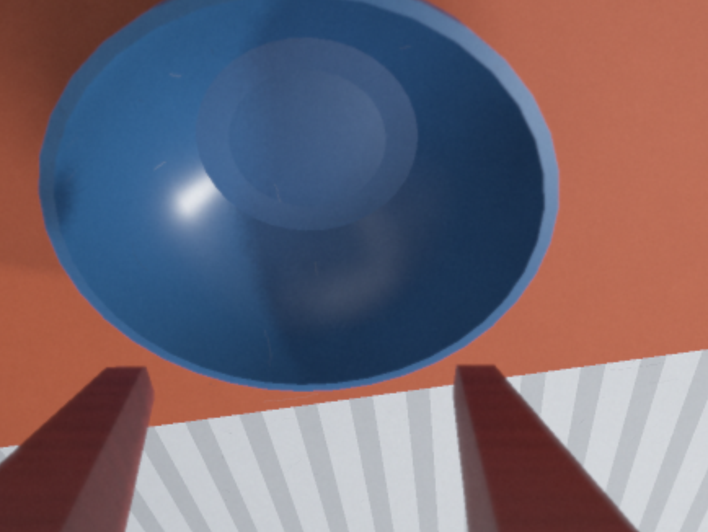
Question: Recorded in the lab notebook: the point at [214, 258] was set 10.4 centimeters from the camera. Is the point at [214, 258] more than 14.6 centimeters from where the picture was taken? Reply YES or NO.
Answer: NO.

